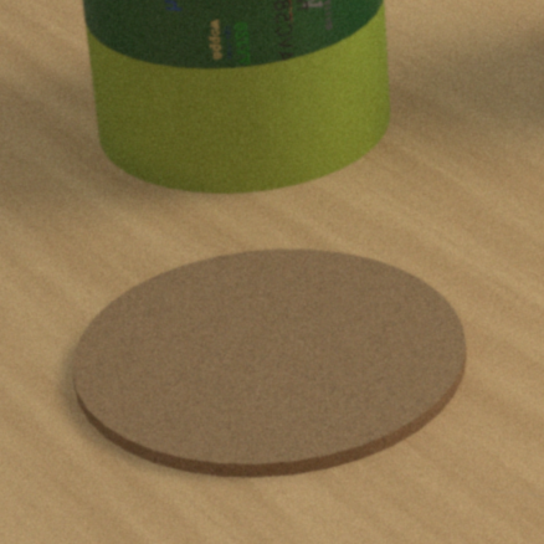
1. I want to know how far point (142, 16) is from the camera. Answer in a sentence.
It's about 71.6 cm away.
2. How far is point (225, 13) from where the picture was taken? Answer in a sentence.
The camera is 70.8 cm from point (225, 13).
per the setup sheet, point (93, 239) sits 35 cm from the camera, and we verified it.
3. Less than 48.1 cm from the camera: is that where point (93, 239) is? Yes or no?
Yes
